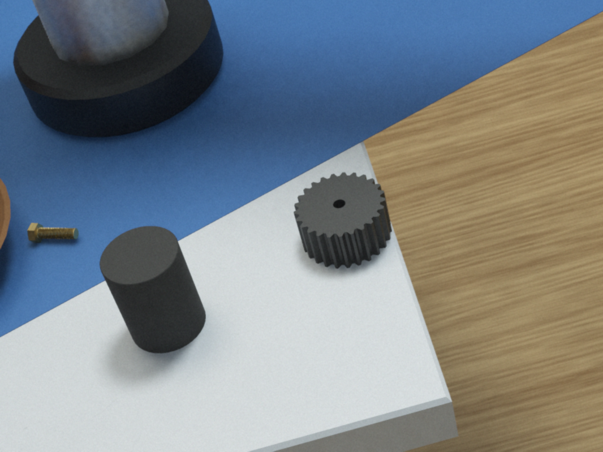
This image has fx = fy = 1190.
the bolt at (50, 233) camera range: 61.7cm
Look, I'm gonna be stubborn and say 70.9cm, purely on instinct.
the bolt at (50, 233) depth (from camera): 61.7cm
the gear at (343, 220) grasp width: 4.4cm
